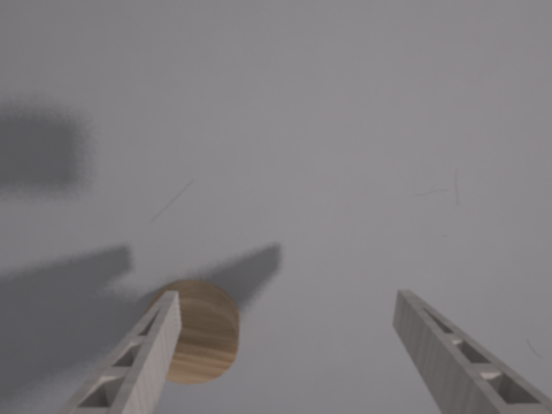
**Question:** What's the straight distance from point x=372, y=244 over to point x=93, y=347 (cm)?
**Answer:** approx. 19.1 centimeters

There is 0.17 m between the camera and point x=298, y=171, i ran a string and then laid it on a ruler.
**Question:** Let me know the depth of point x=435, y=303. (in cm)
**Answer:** approx. 20.2 centimeters

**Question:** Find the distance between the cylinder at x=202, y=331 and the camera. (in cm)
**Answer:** approx. 17.1 centimeters

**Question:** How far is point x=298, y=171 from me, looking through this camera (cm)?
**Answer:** 17 centimeters

